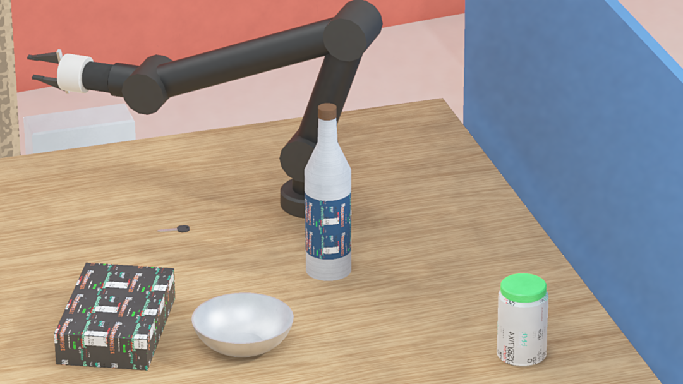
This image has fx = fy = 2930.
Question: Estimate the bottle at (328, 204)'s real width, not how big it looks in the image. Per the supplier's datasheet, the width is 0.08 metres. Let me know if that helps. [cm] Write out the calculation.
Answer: Real size = 8.0 cm, as given
There's nothing to calculate: the width is 8.0 cm.
